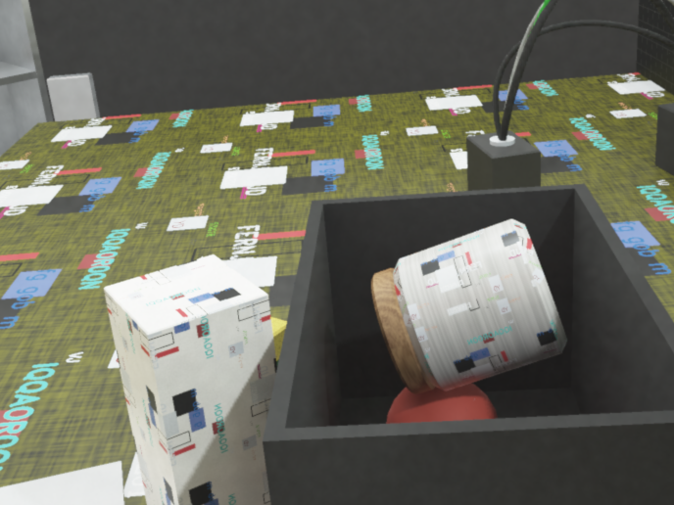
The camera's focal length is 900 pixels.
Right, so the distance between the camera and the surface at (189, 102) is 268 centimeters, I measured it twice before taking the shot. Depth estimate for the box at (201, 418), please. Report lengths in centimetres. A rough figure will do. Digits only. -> 39
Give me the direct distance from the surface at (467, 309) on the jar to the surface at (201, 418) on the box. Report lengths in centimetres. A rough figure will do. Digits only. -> 13
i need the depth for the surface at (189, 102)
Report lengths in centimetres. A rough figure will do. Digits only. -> 268
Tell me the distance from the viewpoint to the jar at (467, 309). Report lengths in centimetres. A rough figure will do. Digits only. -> 42
